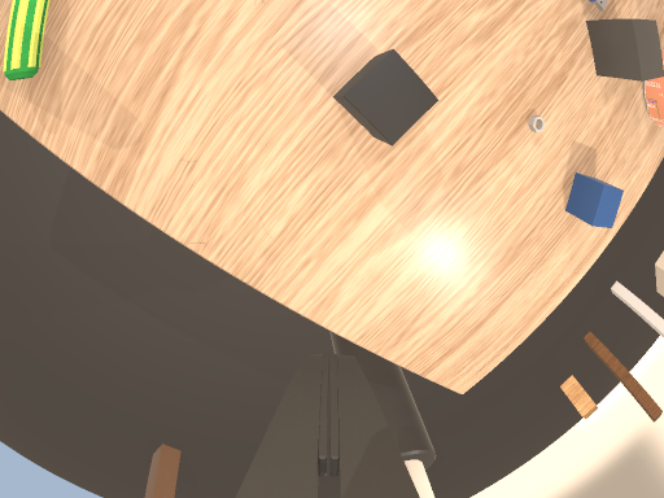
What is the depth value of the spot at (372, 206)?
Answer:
about 17.1 cm
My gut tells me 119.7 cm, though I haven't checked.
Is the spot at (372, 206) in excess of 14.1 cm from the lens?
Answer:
yes
